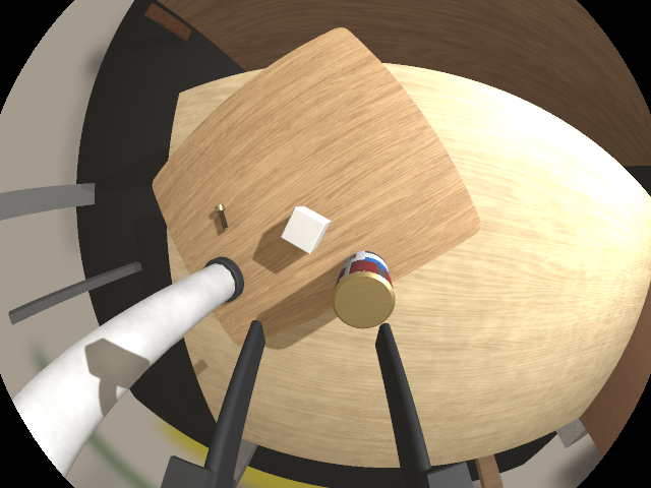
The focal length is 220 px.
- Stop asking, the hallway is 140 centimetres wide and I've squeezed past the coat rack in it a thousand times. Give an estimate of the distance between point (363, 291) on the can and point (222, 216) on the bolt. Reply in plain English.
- About 27.9 centimetres.
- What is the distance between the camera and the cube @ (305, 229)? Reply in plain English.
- I'd say 29.7 centimetres.
